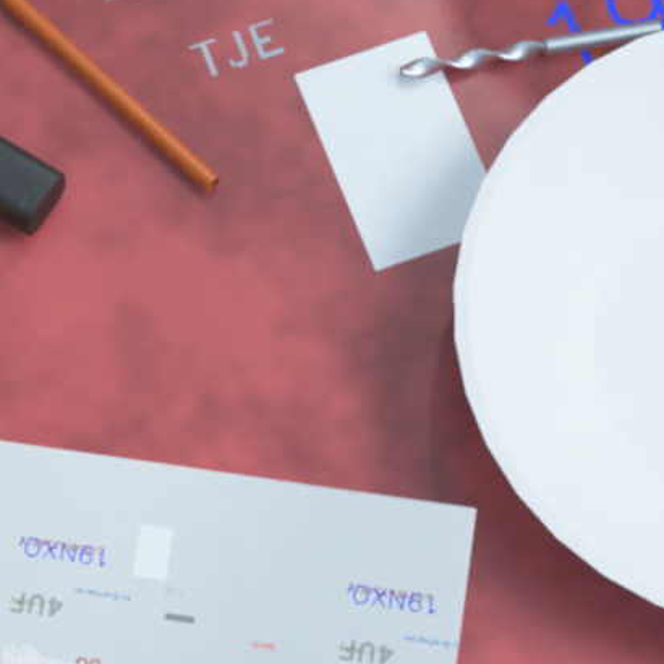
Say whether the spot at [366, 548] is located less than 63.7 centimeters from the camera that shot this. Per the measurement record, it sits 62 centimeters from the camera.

yep

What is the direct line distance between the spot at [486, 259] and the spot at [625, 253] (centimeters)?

3.5

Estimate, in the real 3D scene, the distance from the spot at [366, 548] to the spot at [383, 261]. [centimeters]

8.6

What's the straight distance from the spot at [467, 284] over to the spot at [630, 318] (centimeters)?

3.9

